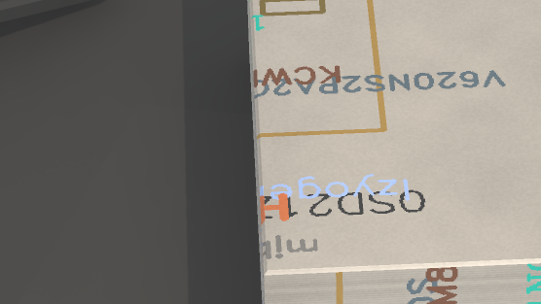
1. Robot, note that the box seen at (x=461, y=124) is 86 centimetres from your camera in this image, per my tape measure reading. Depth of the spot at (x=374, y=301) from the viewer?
81.7 centimetres
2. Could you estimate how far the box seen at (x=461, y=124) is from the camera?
86 centimetres
